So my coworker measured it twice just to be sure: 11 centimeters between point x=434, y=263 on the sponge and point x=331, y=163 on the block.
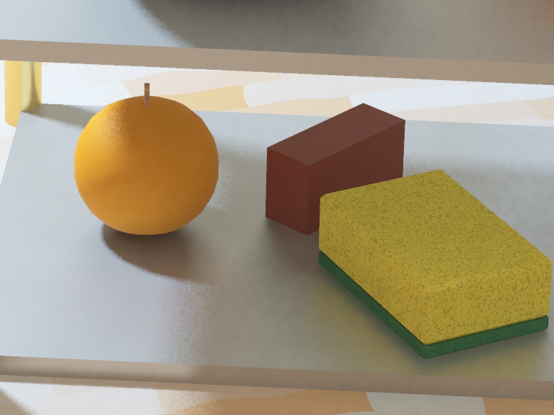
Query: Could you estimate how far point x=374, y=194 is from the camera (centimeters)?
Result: It's 156 centimeters away.
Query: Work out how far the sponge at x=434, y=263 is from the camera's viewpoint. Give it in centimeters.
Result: 150 centimeters.
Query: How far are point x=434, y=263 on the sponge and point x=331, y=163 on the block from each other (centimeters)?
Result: I'll go with the given 11 centimeters.
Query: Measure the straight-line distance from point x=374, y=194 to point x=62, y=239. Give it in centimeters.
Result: I get 15 centimeters.
